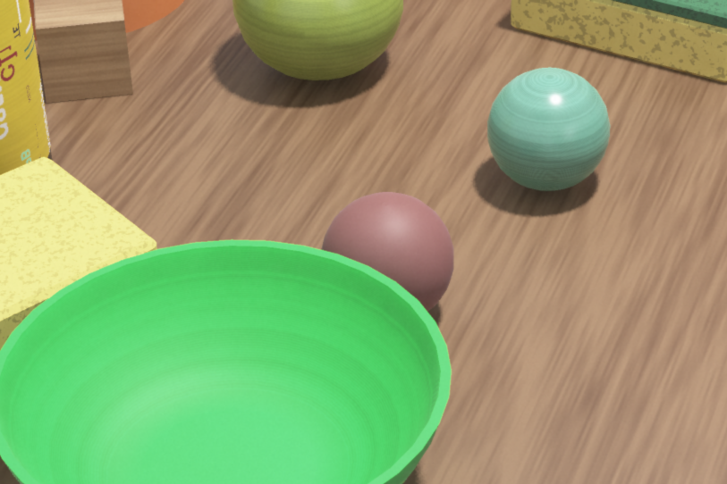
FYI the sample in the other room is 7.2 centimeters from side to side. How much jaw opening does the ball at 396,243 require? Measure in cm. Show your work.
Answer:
Distance from the camera: about 65.4 cm
Opposite edges: (343, 209), (451, 272)
Size in pixels = sqrt((451 - 343)^2 + (272 - 209)^2) = 125 px
Focal length: about 2070 px
True size = distance from the camera * size in pixels / focal length = 65.4 * 125 / 2070 = 3.9 cm
